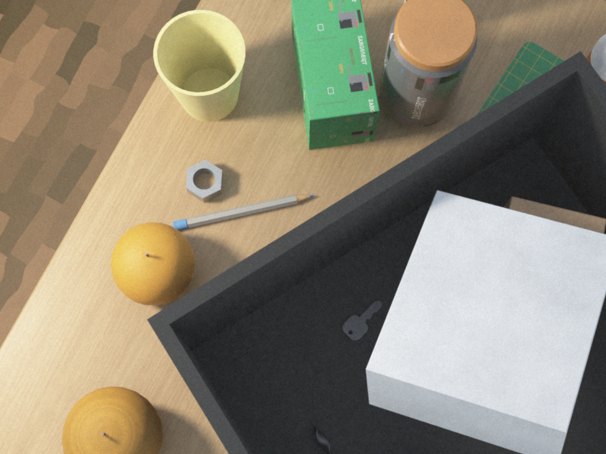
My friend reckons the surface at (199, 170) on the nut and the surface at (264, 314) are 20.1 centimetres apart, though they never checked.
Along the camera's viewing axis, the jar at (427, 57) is 87.3 centimetres out.
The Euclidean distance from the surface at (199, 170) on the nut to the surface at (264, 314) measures 14.6 centimetres.
